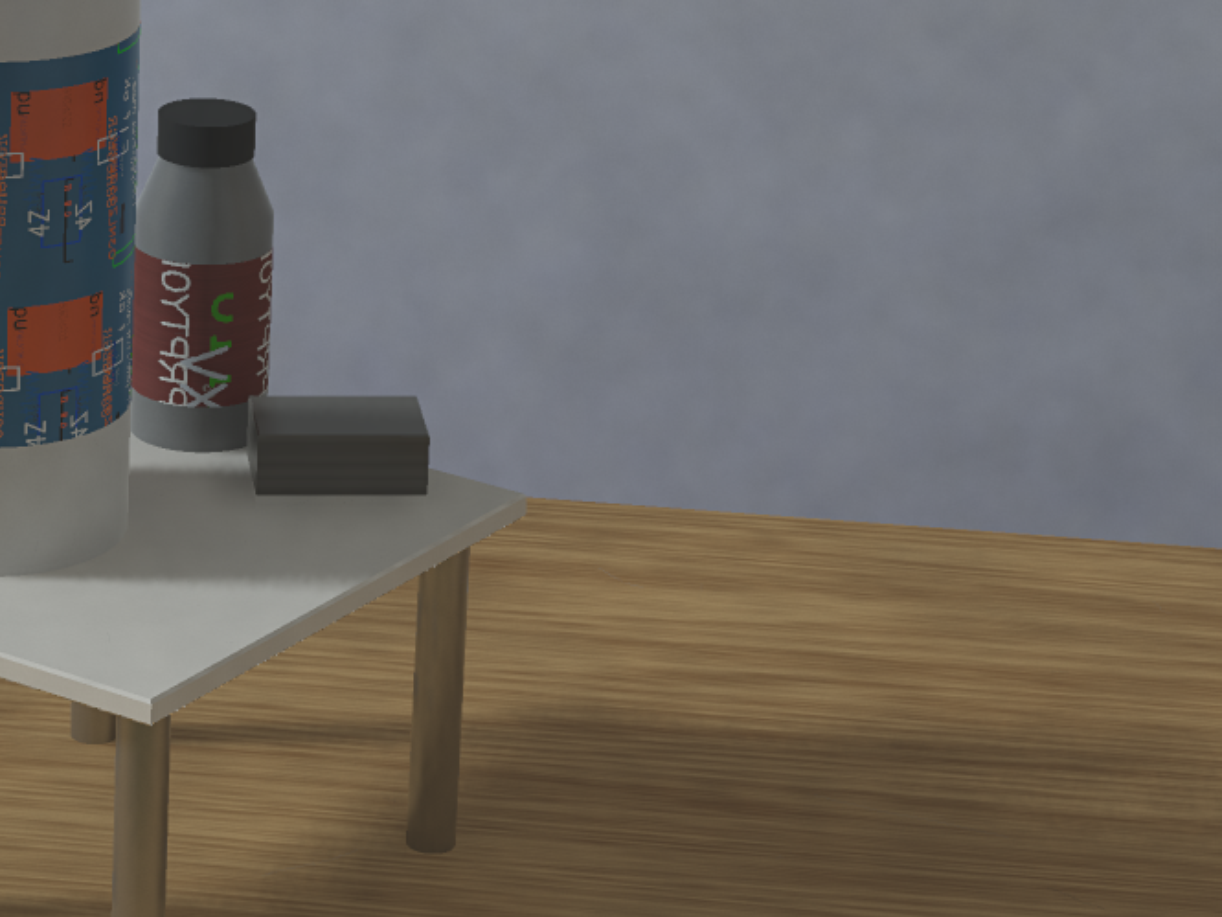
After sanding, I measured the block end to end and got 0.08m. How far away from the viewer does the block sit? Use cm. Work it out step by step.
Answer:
True size = 8.0 cm (your figure)
Edges: (247, 445), (429, 445)
Apparent size = 429 - 247 = 182 px
Focal length ~ 4840 px
Depth = focal length * true size / apparent size = 4840 * 8.0 / 182 = 212.7 cm
